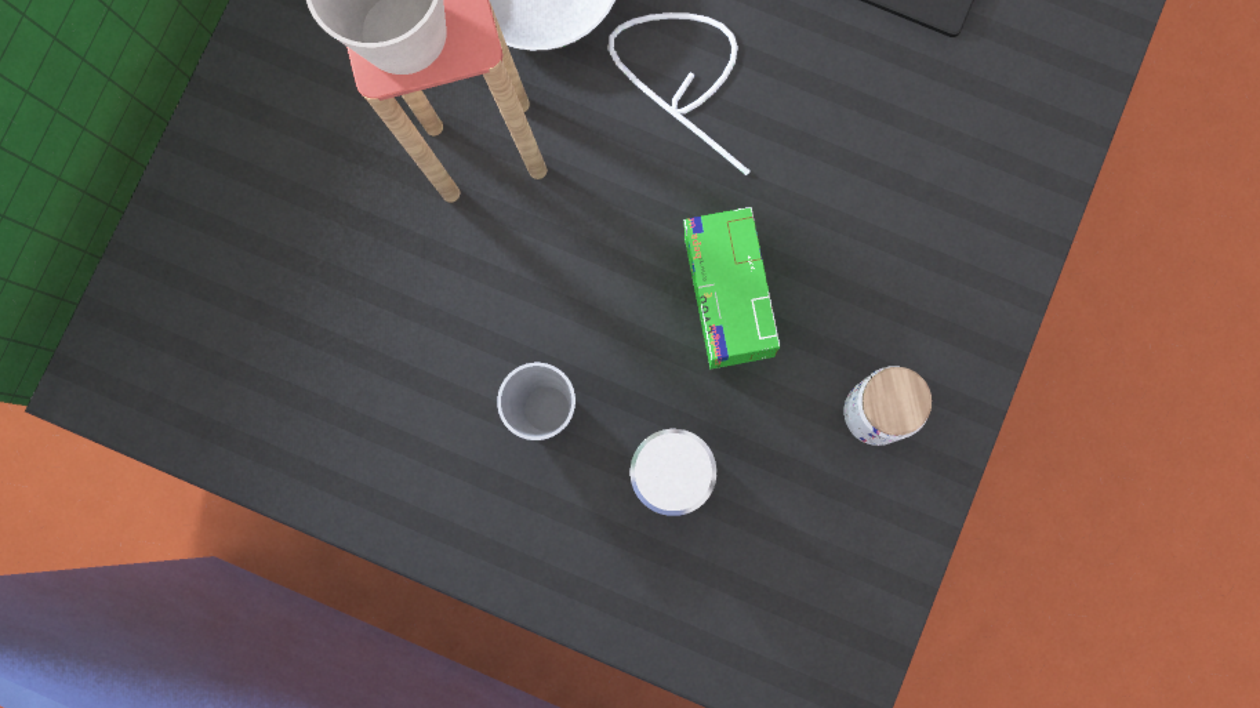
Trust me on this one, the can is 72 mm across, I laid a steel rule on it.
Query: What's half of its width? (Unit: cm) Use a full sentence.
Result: That would be 3.6 cm.
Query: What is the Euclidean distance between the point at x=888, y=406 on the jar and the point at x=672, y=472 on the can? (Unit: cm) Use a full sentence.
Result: The Euclidean distance from the point at x=888, y=406 on the jar to the point at x=672, y=472 on the can measures 19.2 cm.
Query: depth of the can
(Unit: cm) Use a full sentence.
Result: The range from the camera to the can is 110 cm.
